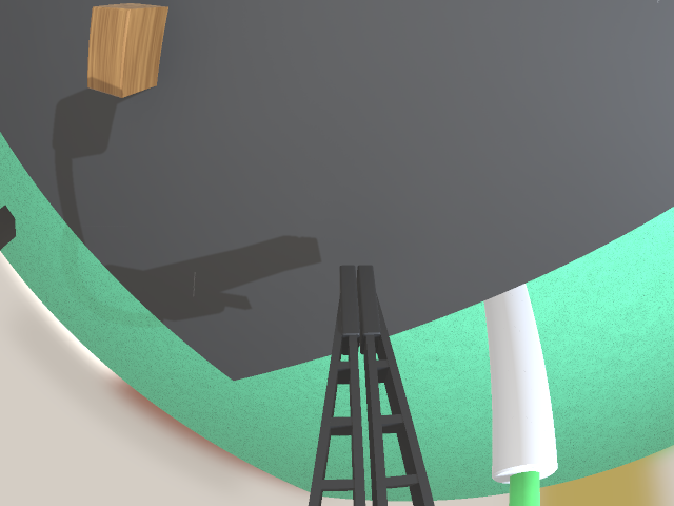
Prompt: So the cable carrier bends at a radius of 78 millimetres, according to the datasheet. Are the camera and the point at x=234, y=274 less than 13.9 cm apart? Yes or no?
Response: No

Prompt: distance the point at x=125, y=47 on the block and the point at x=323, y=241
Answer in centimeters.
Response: Approximately 14.4 cm

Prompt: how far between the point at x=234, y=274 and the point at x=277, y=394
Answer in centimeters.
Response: Approximately 220.3 cm

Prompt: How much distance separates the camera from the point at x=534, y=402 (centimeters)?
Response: Approximately 34.3 cm

